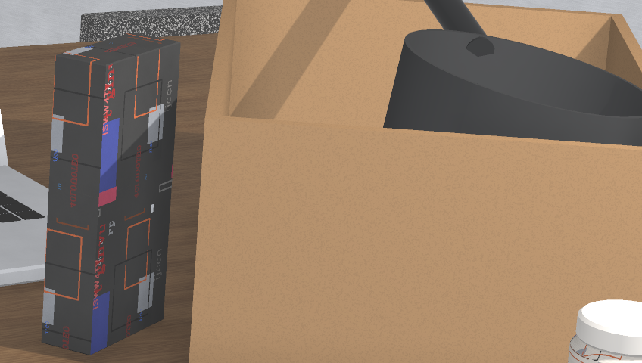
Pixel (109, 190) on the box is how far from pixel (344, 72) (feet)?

About 1.2 ft apart.

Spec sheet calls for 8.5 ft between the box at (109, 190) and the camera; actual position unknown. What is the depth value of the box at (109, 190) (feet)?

Approximately 5.2 ft.

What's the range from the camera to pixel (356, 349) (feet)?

Roughly 5.1 ft from the viewpoint.

